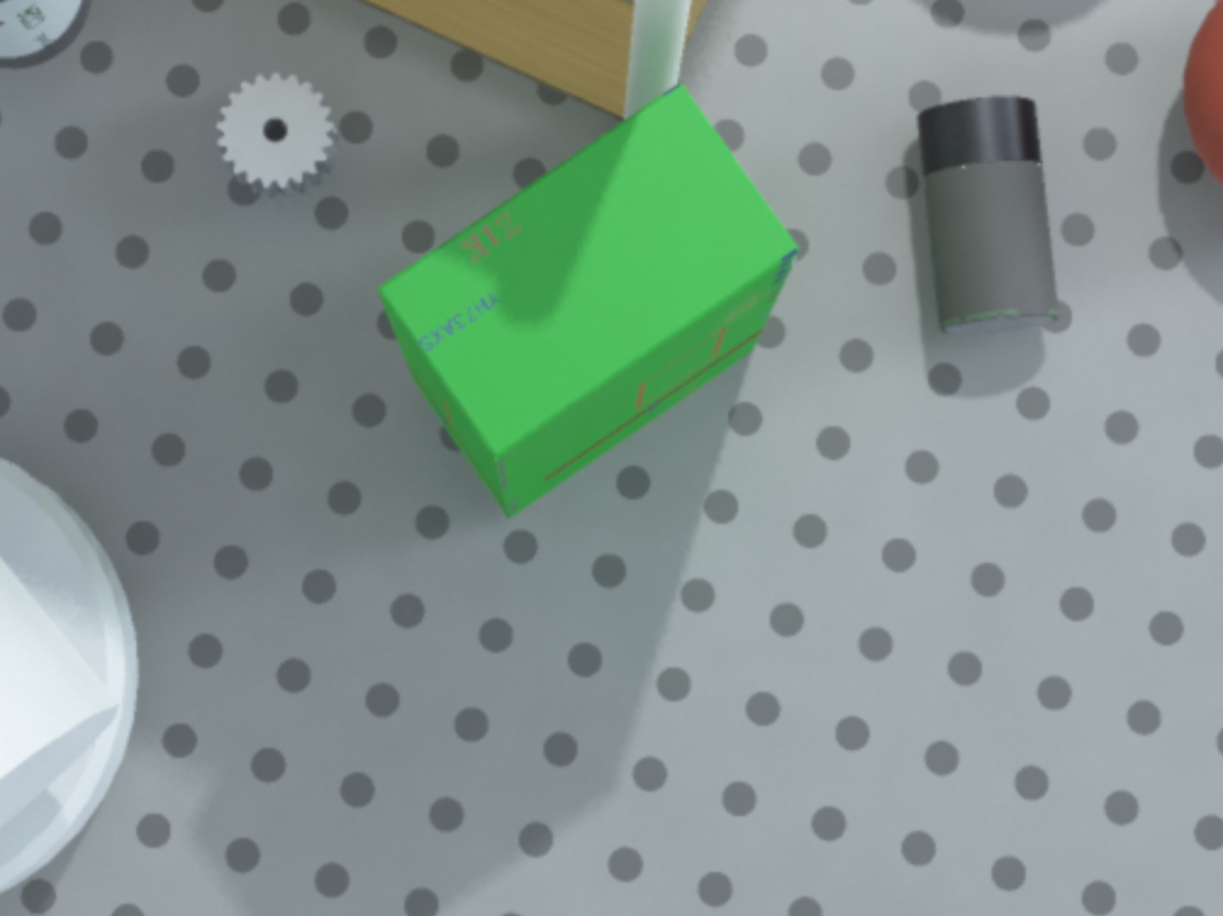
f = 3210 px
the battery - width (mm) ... 32
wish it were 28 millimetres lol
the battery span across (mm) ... 32
